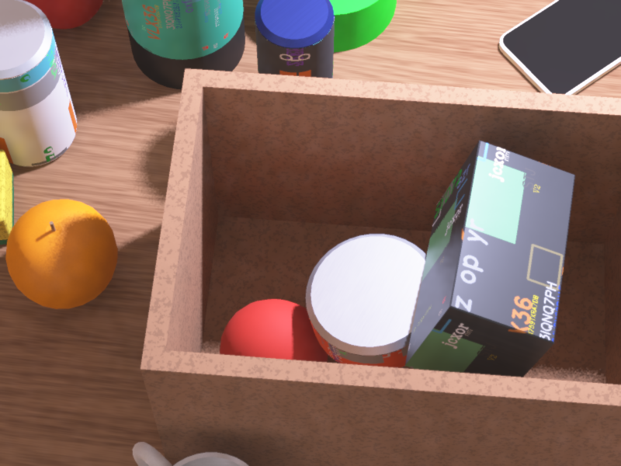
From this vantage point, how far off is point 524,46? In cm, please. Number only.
107
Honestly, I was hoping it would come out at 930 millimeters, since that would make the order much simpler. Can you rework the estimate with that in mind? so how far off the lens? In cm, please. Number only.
107
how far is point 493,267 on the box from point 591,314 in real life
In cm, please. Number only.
20.2
